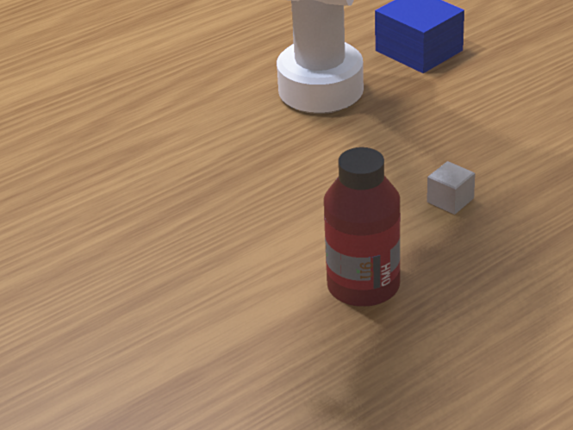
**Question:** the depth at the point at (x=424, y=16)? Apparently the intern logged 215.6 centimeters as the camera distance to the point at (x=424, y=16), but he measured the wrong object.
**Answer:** around 112.6 centimeters

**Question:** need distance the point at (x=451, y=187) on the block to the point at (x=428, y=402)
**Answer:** around 19.6 centimeters

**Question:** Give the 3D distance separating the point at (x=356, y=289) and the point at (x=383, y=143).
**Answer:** around 19.6 centimeters

